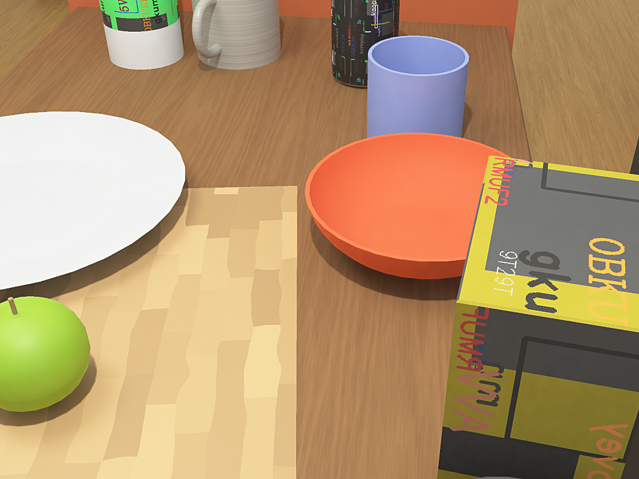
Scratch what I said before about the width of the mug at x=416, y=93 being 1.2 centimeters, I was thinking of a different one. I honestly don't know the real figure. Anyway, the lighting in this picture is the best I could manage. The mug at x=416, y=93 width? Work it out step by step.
Depth ~ 64.5 cm
Opposite edges: (367, 87), (466, 87)
Apparent span = 466 - 367 = 99 px
Focal length ~ 780 px
Real span = depth * apparent span / focal length = 64.5 * 99 / 780 = 8.2 cm
